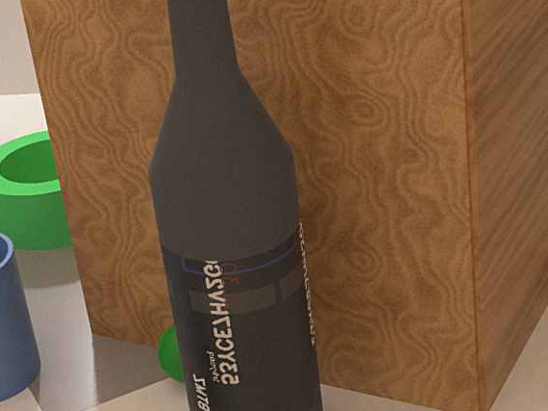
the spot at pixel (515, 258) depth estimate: 78 centimetres
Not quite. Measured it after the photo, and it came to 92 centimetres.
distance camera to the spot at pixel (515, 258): 92 centimetres
